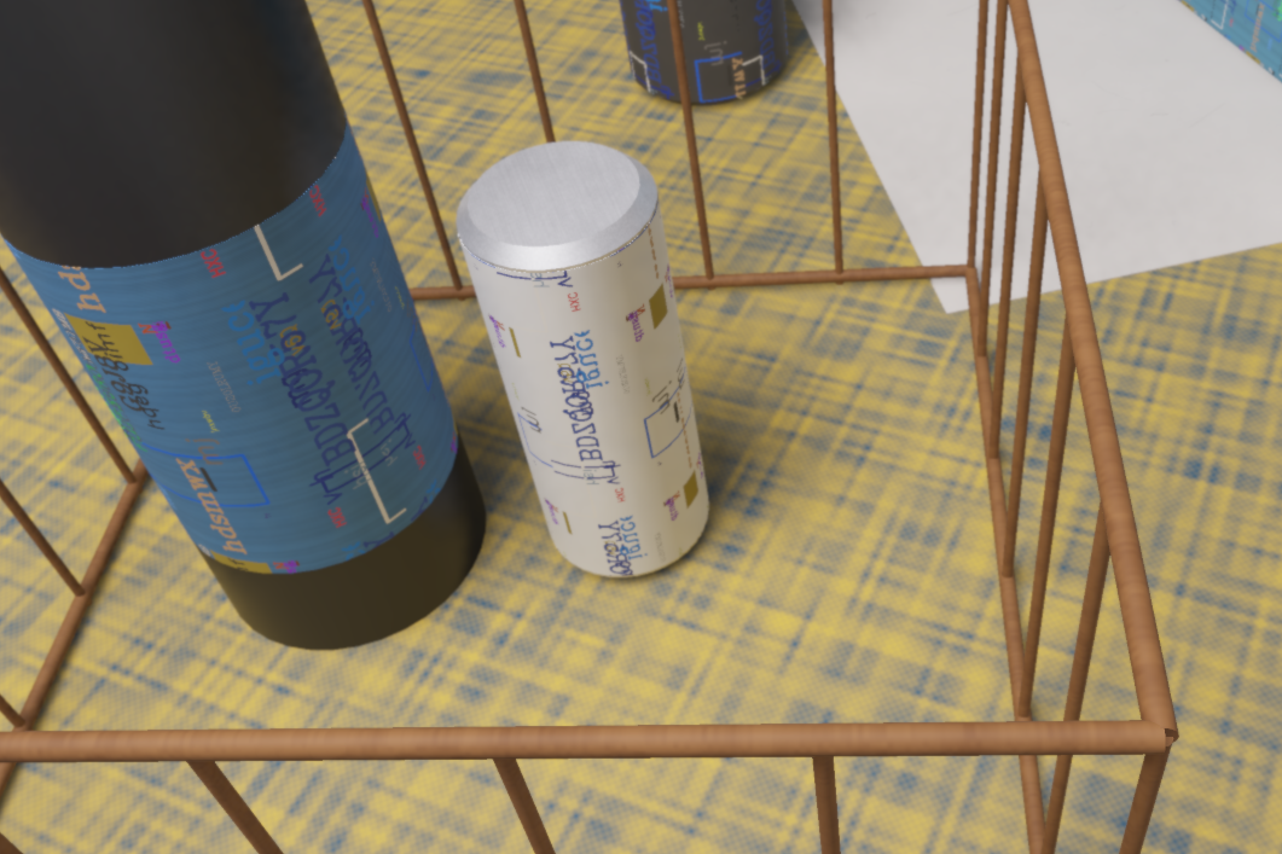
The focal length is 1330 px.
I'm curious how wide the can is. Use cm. approx. 5.1 centimeters
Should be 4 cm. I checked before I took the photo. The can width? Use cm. 4 centimeters
